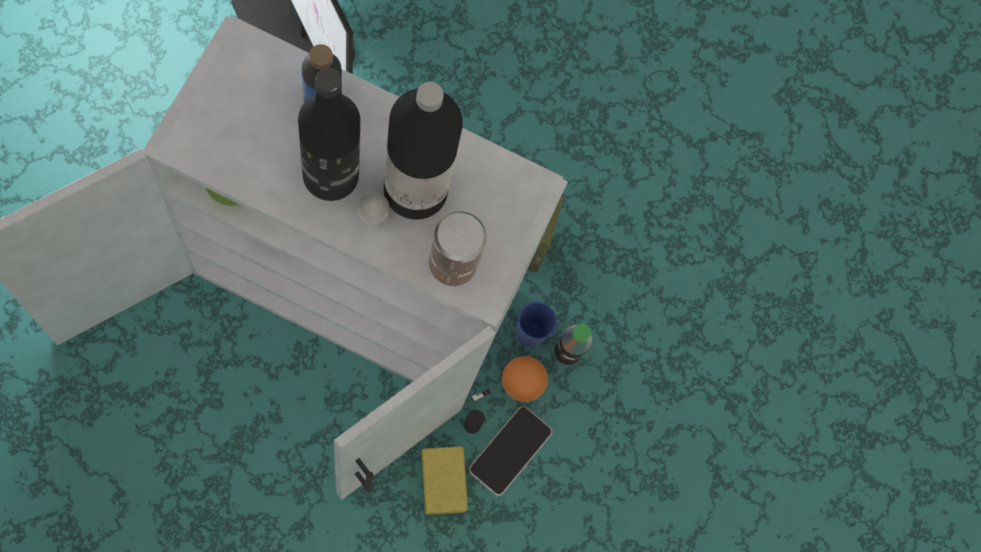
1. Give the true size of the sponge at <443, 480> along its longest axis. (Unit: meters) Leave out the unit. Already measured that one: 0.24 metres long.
0.24
